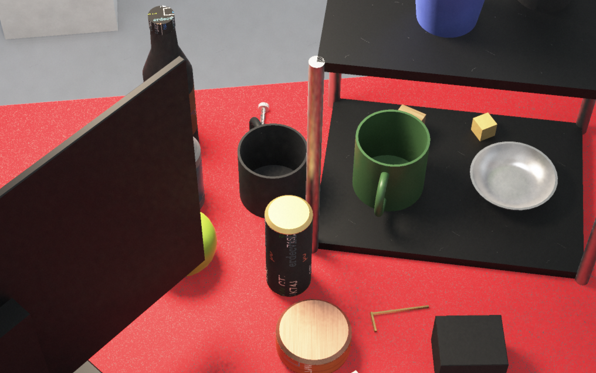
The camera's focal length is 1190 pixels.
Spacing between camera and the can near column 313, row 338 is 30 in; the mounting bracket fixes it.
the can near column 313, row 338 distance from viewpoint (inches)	30
